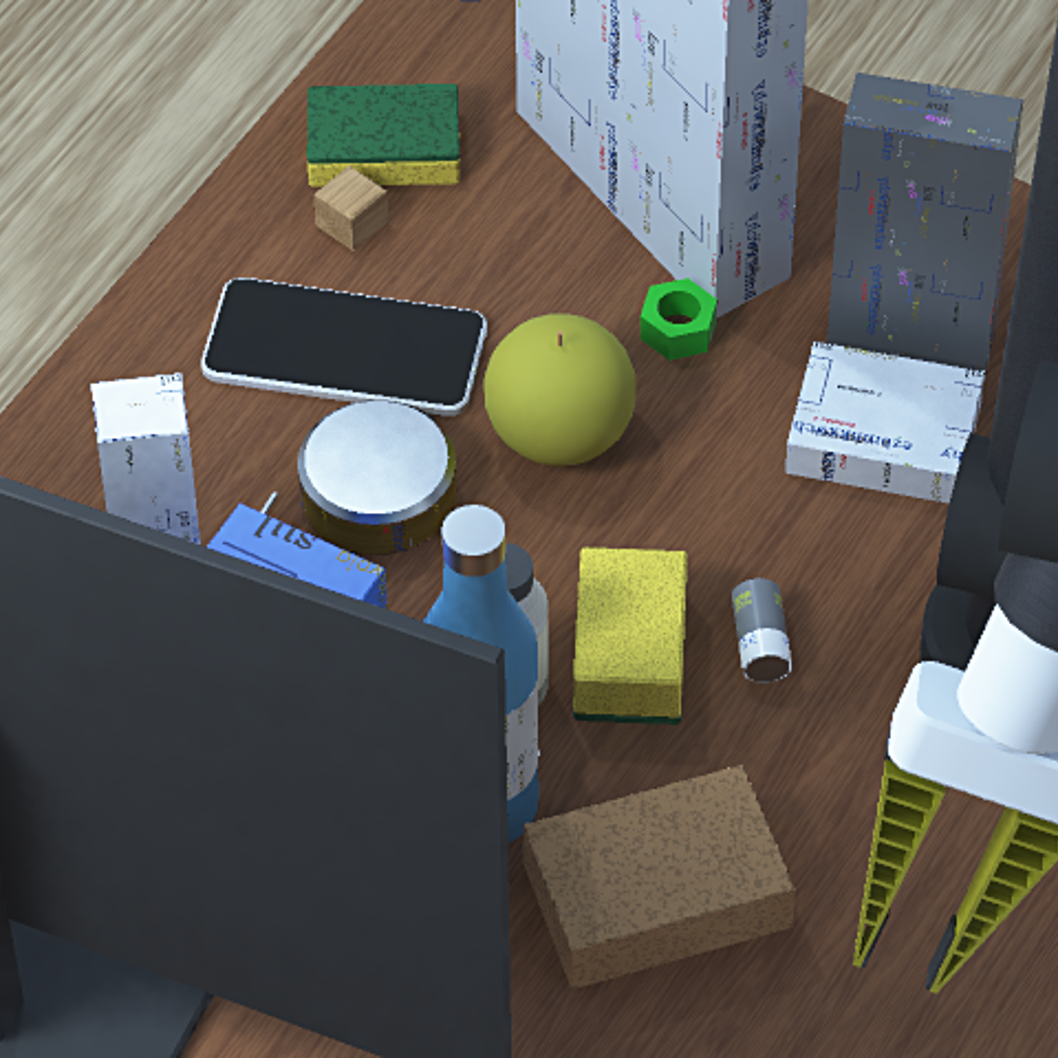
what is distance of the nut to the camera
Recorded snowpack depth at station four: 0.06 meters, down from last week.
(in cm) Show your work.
True span ≈ 4.0 cm
Edge pixels: (642, 319), (715, 319)
Apparent span = 715 - 642 = 73 px
Focal length ≈ 4440 px
Depth = focal length × true span / apparent span = 4440 × 4.0 / 73 = 243.3 cm
